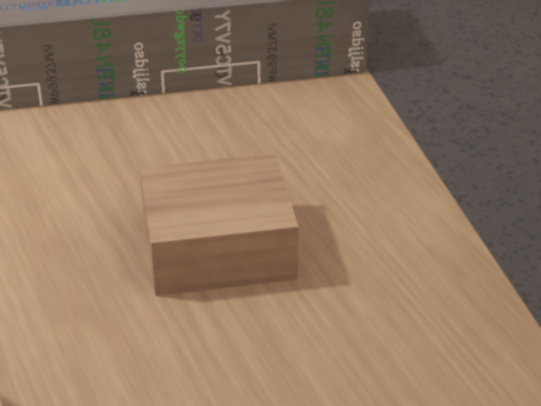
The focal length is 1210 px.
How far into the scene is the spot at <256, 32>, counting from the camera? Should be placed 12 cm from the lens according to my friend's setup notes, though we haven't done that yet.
47.3 cm
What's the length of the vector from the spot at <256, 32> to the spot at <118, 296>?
13.7 cm
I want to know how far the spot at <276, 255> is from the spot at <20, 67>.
14.3 cm
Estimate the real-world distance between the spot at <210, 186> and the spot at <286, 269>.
3.7 cm
